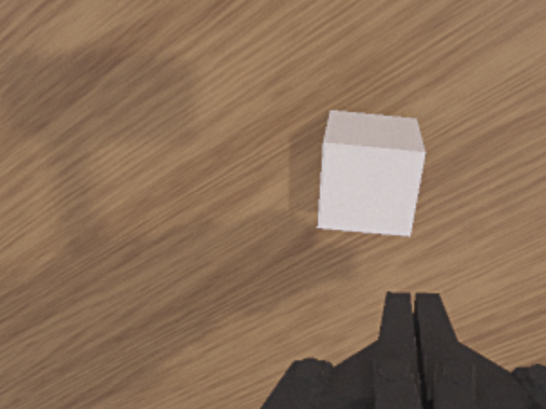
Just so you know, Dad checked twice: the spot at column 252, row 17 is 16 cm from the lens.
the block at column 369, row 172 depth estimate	15 cm
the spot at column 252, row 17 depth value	16 cm
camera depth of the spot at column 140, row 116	19 cm
